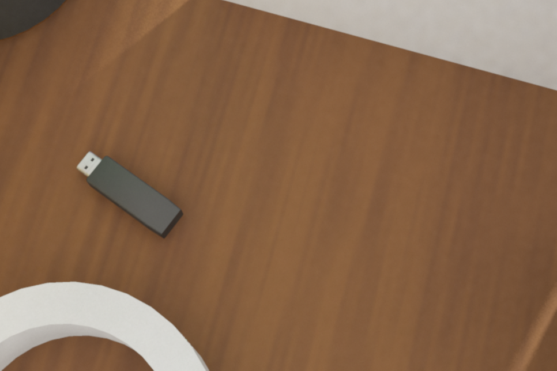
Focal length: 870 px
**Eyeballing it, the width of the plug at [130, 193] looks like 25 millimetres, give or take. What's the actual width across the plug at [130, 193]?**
Around 12 millimetres, I'd say.

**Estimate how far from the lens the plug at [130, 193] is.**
Somewhere near 307 millimetres.

